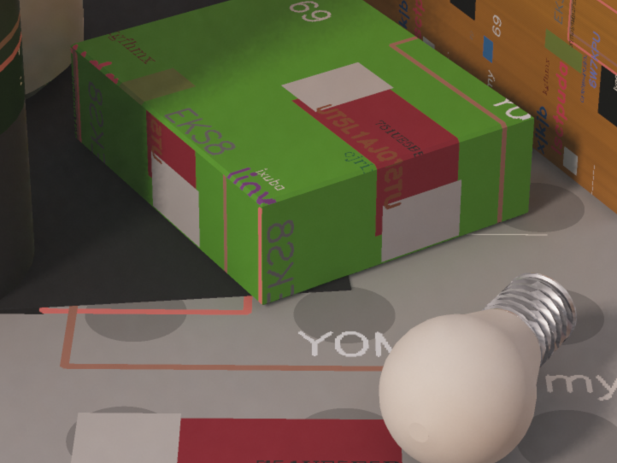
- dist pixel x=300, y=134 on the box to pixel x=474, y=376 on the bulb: 10 cm.
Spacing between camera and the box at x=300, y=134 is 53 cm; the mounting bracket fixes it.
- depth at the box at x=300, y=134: 53 cm.
